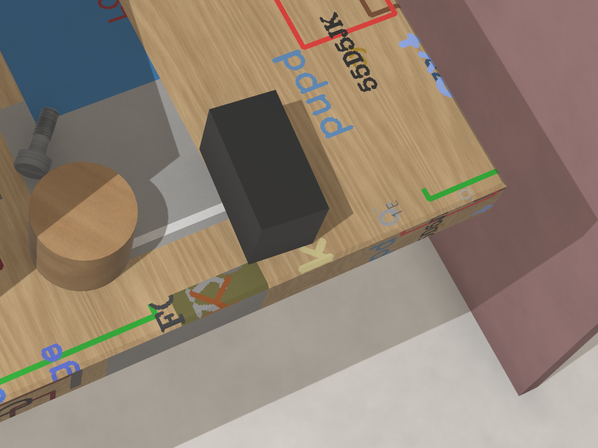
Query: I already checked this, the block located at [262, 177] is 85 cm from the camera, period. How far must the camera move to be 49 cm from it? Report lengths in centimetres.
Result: 36
